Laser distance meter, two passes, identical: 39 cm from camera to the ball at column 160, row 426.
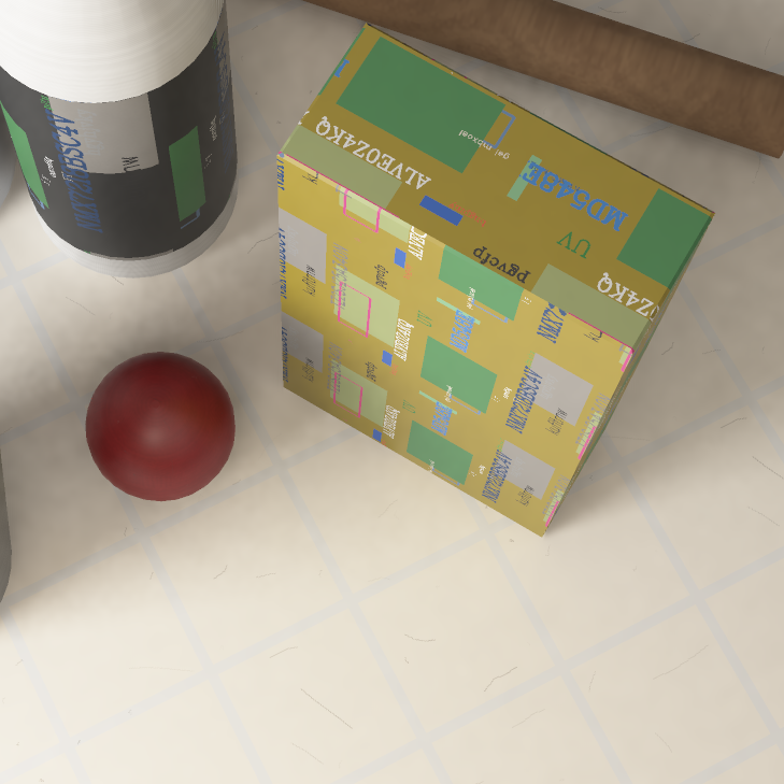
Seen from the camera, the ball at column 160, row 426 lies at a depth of 39 cm.
